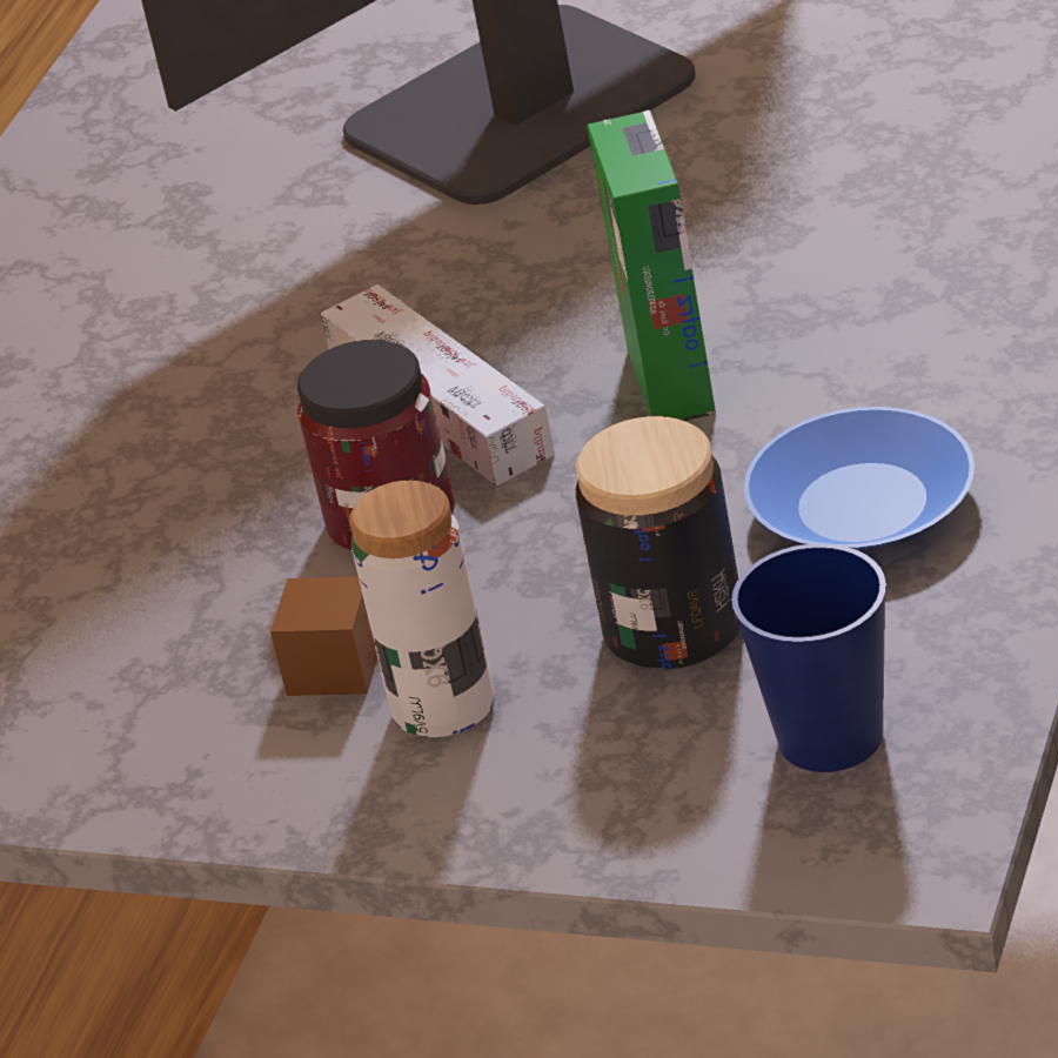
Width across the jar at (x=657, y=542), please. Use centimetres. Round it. 8
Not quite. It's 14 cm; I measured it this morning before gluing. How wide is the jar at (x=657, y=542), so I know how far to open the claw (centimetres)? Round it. 14
